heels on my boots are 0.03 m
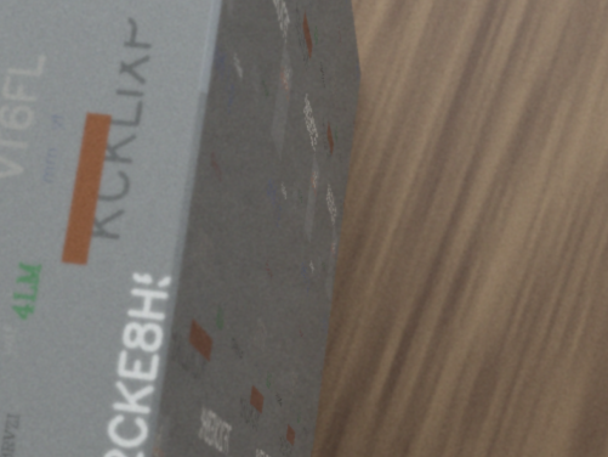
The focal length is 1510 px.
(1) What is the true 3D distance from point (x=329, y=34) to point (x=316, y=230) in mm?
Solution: I get 43 millimetres.
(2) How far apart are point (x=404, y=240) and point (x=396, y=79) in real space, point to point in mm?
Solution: Just about 43 millimetres.
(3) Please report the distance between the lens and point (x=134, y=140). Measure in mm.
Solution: The camera is 174 millimetres from point (x=134, y=140).
